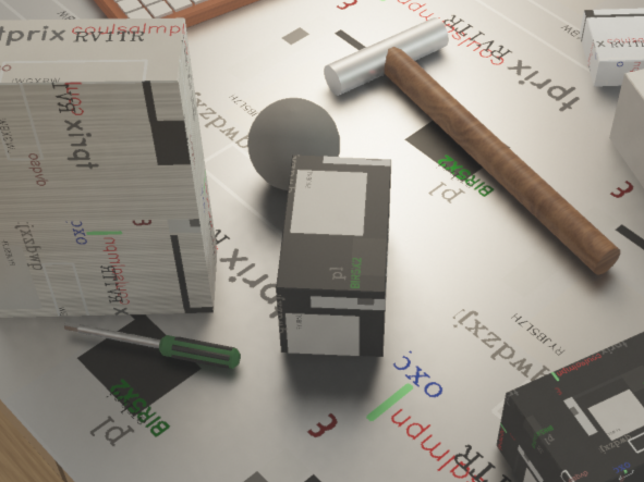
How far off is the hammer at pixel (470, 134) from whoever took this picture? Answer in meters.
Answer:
The depth of the hammer at pixel (470, 134) is 0.904 m.
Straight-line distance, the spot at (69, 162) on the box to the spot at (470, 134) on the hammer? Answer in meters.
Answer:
Straight-line distance, the spot at (69, 162) on the box to the spot at (470, 134) on the hammer: 0.331 m.
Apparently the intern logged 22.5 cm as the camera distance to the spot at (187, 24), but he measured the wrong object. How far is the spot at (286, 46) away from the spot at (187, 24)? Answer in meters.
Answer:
A string stretched from the spot at (286, 46) to the spot at (187, 24) would measure 0.088 m.
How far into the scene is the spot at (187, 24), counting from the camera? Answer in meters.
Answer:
The spot at (187, 24) has a depth from the camera of 1.026 m.
